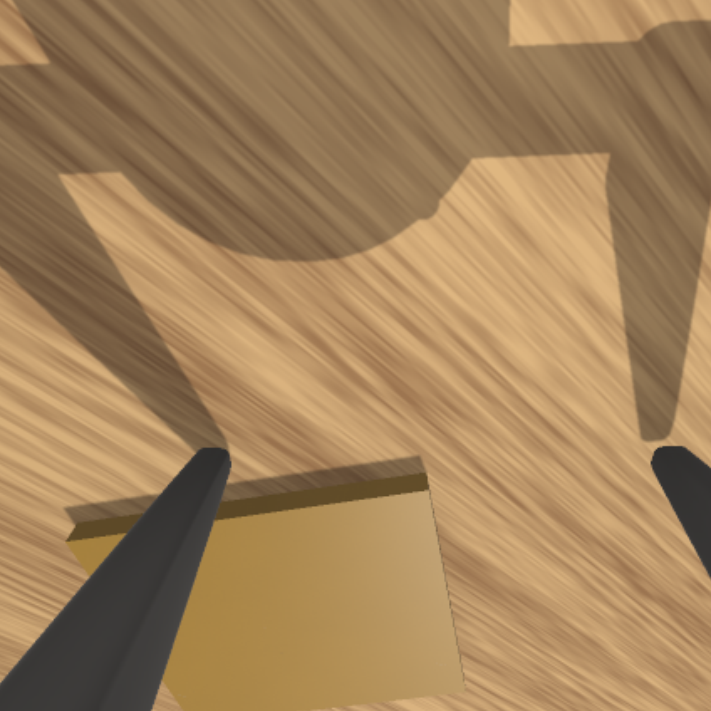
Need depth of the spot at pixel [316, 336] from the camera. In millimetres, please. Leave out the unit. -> 91
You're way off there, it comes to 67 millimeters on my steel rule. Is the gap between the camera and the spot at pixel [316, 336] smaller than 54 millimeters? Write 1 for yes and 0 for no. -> 0
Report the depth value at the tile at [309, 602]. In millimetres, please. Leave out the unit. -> 91
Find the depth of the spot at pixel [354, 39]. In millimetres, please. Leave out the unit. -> 48
